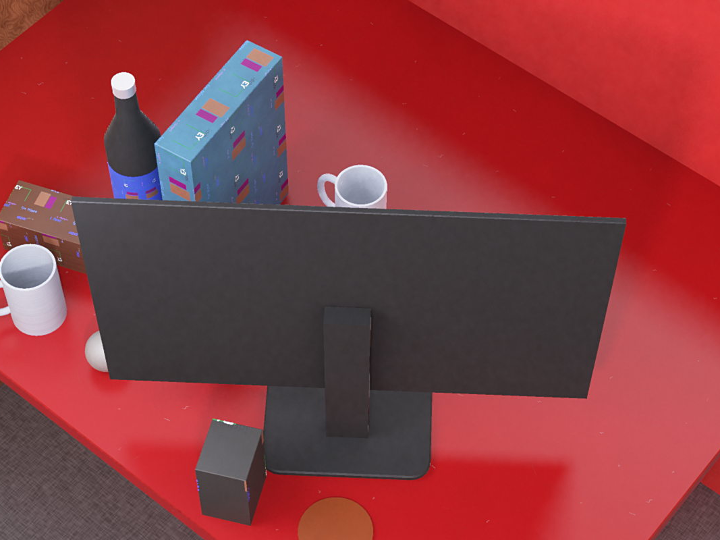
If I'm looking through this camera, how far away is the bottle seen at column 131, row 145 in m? About 2.26 m
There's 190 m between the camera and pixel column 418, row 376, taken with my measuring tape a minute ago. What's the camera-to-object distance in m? About 2.15 m, going by the photo. Is 190 m a typo?
